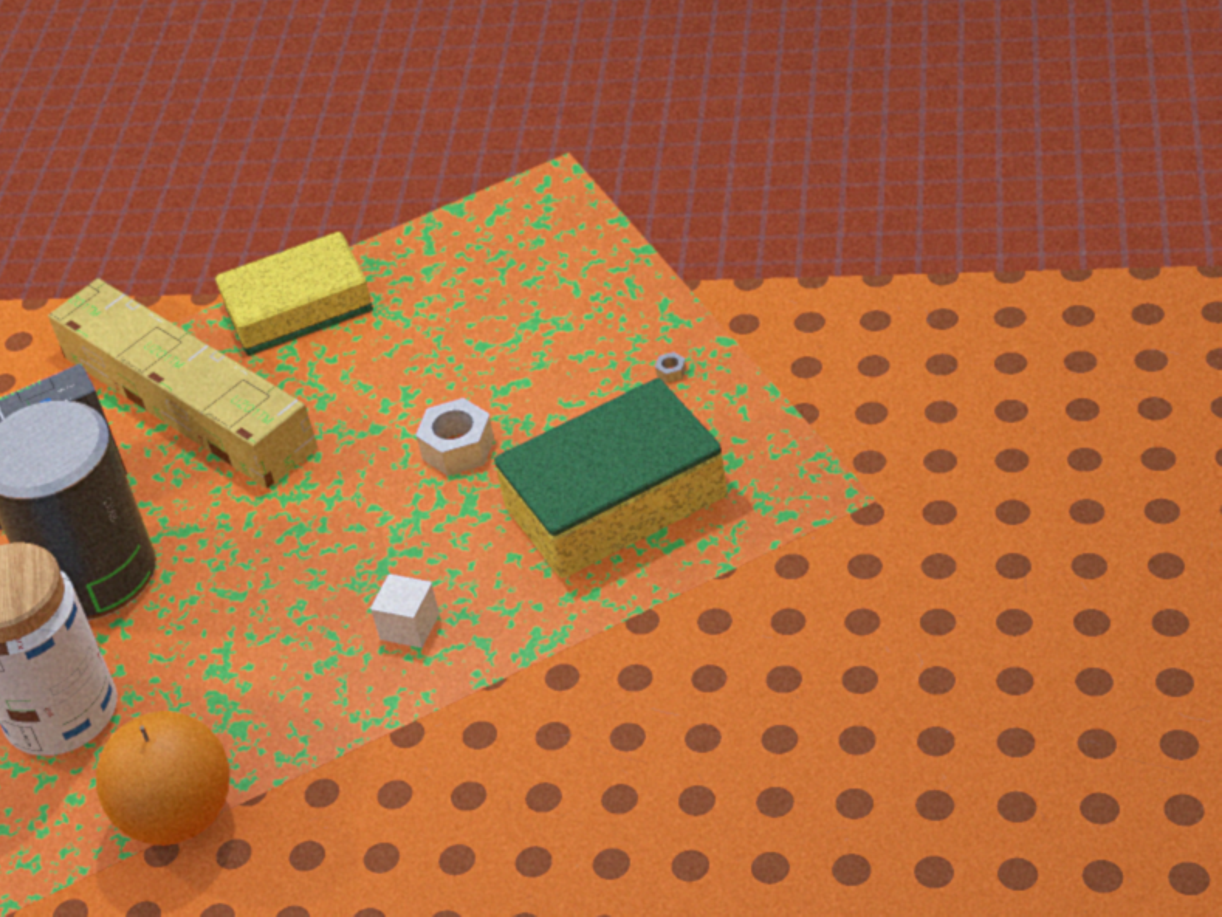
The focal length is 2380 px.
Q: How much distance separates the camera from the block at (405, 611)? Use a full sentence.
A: The scene depth at the block at (405, 611) is 1.28 metres.
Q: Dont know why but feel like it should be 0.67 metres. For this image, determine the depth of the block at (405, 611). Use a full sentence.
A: The range from the camera to the block at (405, 611) is 1.28 metres.
